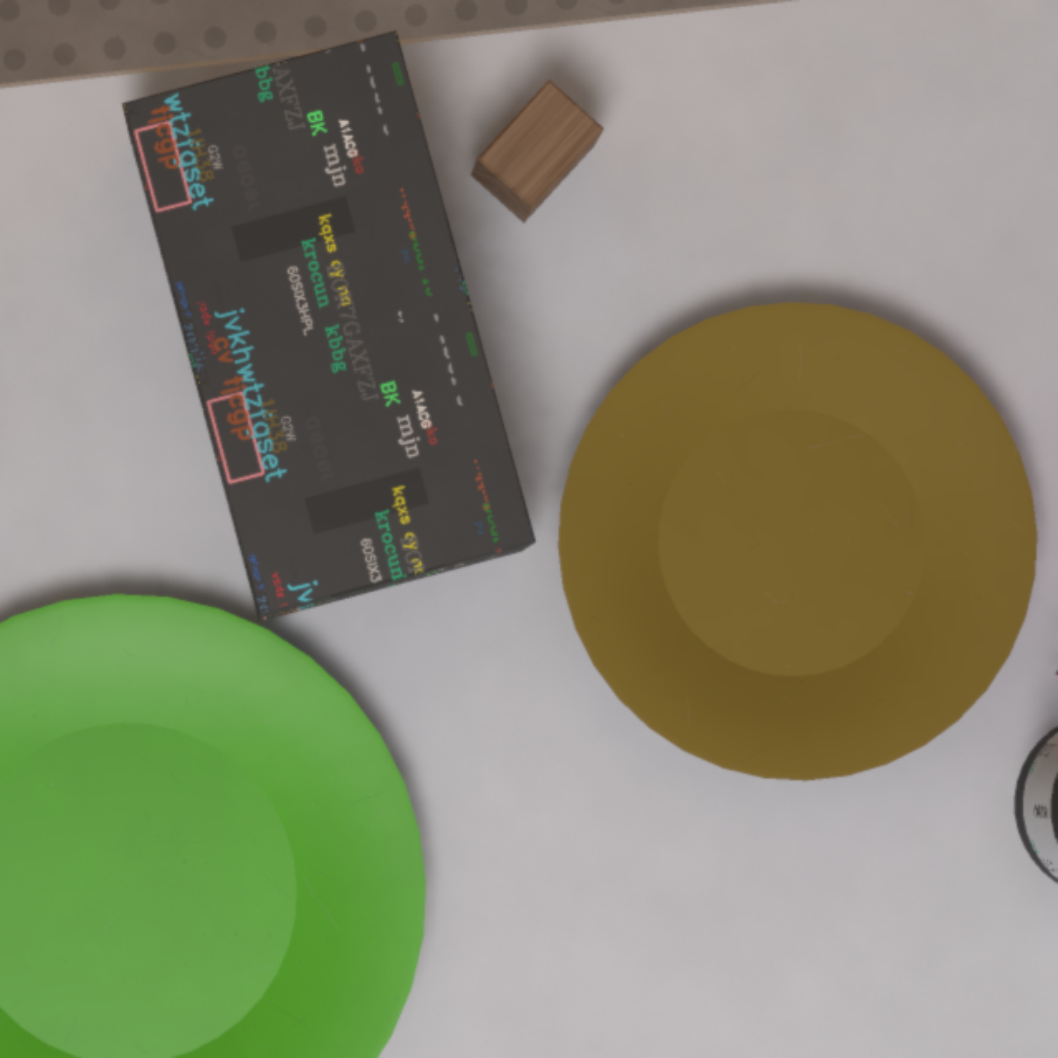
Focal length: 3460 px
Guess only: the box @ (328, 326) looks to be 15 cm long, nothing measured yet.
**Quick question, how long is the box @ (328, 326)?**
18.2 cm.

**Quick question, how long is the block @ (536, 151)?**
4.3 cm.

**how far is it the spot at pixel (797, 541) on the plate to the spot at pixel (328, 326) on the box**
19.2 cm.

